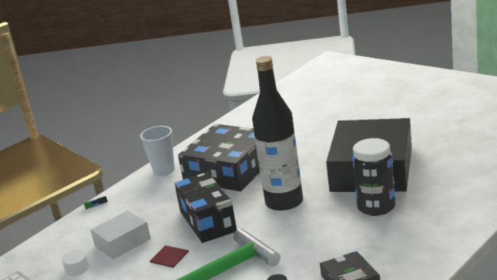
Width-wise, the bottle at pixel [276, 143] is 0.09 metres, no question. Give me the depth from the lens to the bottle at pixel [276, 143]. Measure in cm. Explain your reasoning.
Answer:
Real size ~ 9.0 cm (your figure)
Opposite edges: (254, 136), (293, 130)
Size in the image = sqrt((293 - 254)**2 + (136 - 130)**2) = 39 px
Focal length ~ 860 px
Distance = focal length * real size / size in the image = 860 * 9.0 / 39 = 198.5 cm
